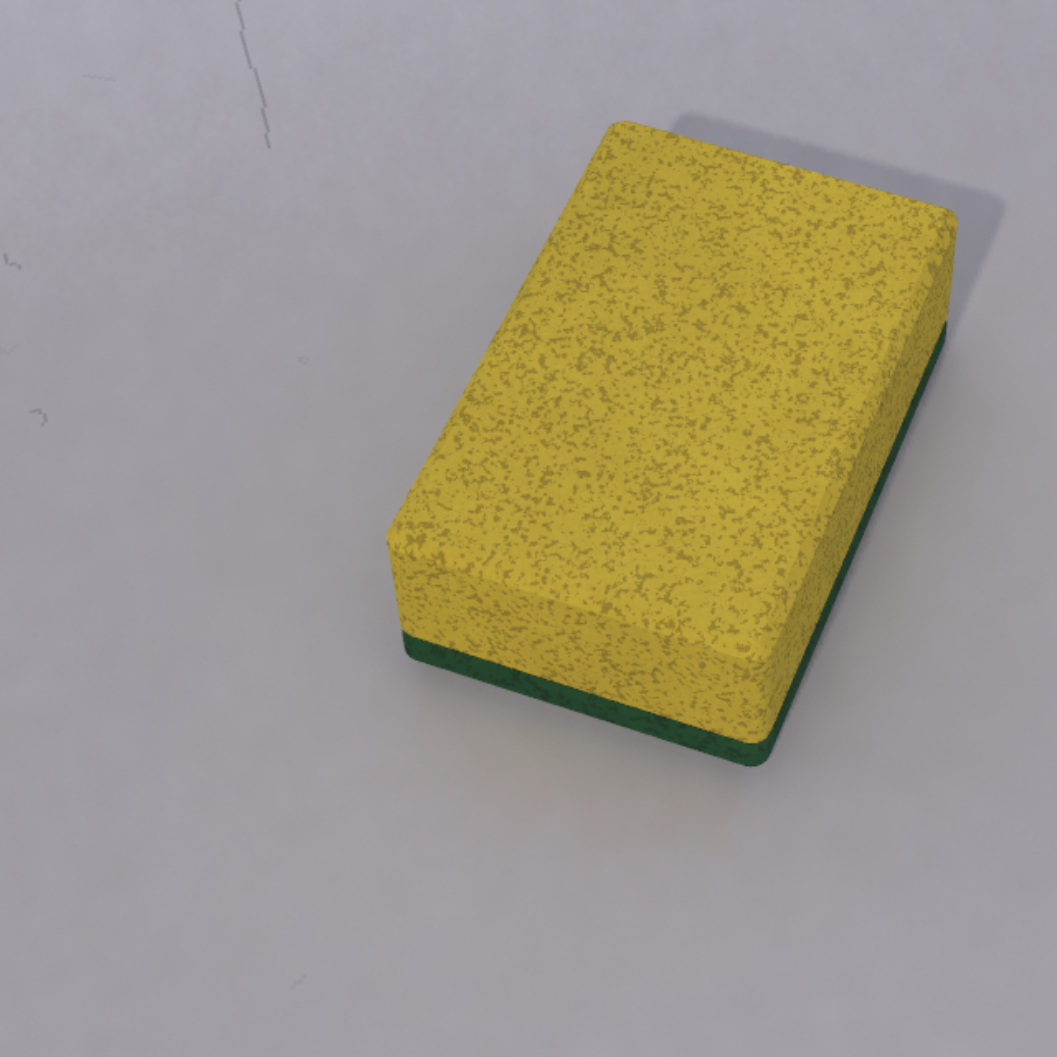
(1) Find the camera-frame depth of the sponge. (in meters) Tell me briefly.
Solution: 0.437 meters, roughly.
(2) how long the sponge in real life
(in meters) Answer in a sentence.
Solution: It comes to about 0.1 meters.
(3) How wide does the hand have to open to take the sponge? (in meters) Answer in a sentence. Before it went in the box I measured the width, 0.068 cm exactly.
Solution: Roughly 0.068 meters. The 0.068 cm figure must have the wrong number or unit.
